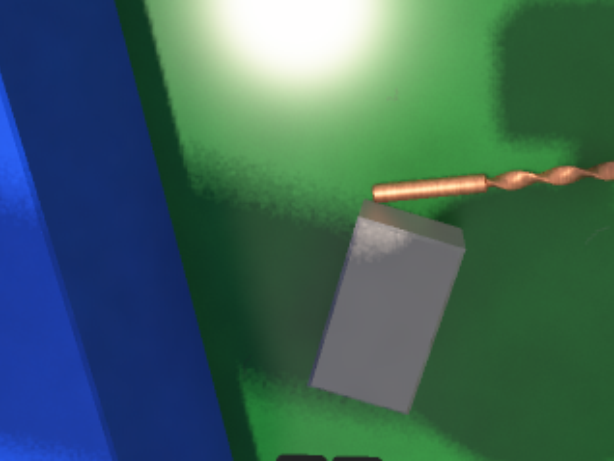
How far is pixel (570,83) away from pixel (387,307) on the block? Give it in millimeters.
roughly 76 millimetres
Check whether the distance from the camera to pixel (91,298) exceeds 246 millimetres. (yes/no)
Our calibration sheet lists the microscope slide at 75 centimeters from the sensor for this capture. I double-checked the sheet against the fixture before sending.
no
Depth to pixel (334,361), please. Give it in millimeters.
roughly 198 millimetres
